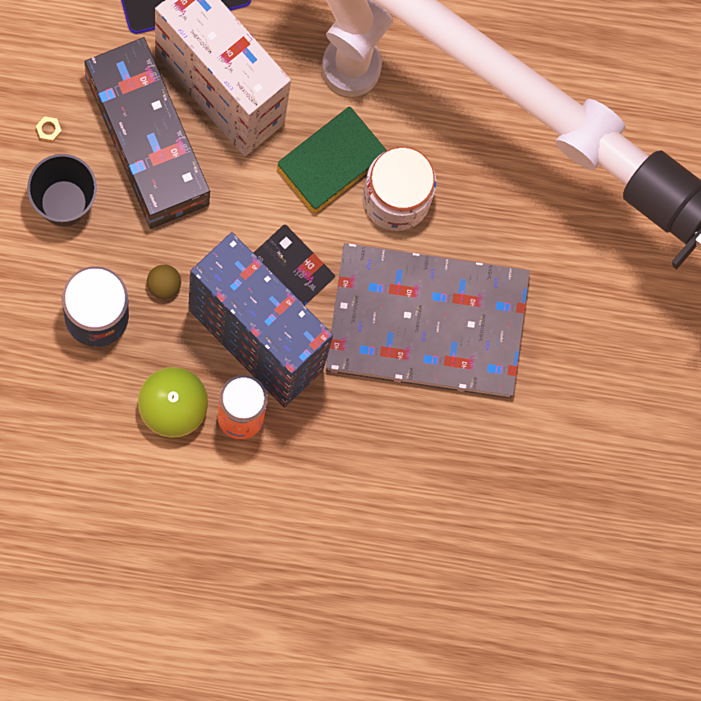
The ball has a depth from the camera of 3.95 metres.
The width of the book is 0.15 metres.
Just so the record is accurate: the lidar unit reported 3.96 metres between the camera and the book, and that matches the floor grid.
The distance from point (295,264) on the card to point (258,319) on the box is 0.26 metres.
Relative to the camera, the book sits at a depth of 3.96 metres.
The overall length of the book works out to 0.22 metres.
